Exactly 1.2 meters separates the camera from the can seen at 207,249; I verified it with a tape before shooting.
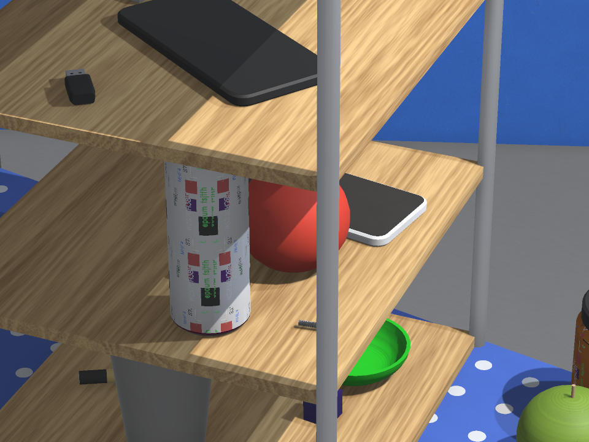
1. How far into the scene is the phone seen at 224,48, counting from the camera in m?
approx. 1.24 meters
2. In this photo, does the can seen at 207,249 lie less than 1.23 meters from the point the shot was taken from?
yes
